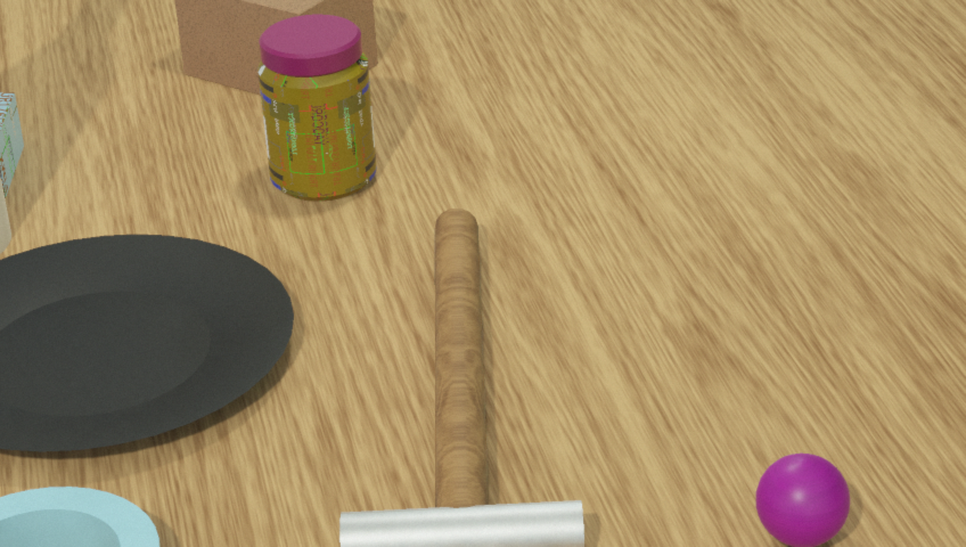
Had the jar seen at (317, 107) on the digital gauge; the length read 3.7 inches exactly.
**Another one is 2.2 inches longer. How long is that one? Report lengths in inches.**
5.9 inches

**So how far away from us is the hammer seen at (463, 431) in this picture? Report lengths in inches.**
Approximately 33.8 inches

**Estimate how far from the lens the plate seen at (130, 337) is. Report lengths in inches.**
Approximately 38 inches

